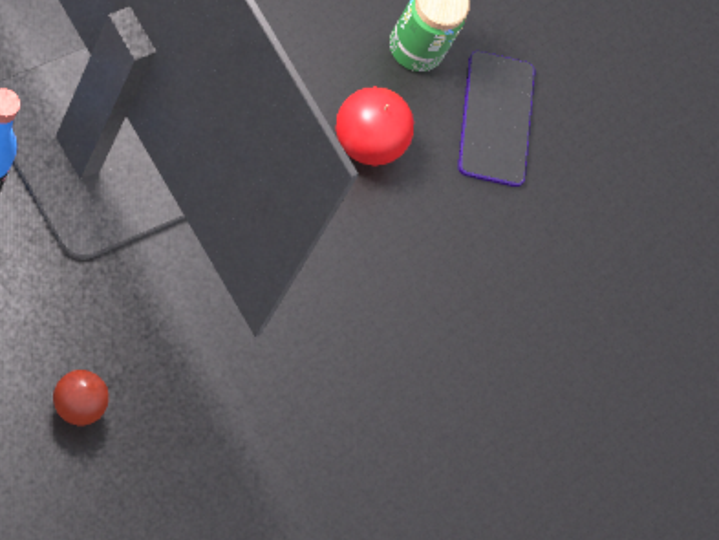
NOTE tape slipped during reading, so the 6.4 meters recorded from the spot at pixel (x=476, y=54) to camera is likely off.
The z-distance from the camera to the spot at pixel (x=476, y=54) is 4.1 meters.
